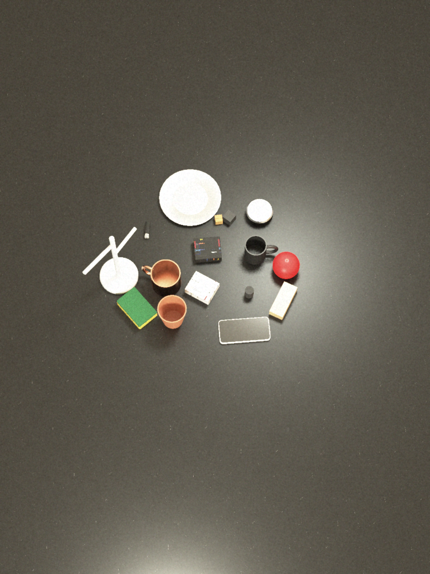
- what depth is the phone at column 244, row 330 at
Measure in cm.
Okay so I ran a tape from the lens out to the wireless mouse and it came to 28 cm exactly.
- around 368 cm
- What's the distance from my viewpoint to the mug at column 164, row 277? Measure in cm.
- around 374 cm
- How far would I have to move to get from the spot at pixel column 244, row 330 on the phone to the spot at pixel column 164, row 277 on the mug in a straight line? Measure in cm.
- around 30 cm
